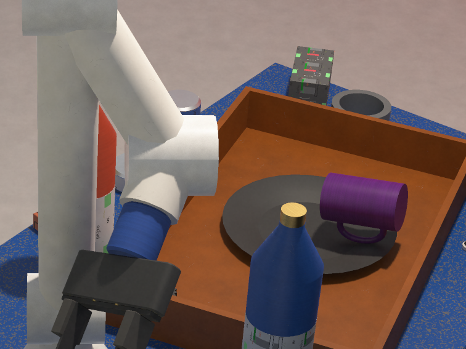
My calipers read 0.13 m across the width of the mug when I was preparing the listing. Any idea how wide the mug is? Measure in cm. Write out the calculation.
Physical size = 13.0 cm (your figure)
No estimate is needed, so the answer is 13.0 cm.
